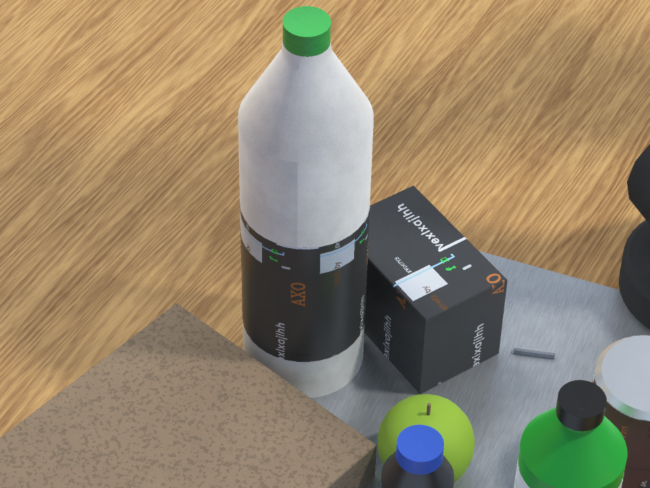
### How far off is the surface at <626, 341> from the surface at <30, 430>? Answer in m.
0.41 metres

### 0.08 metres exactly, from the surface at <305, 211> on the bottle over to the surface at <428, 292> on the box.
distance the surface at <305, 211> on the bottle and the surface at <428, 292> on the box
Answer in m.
0.08 metres

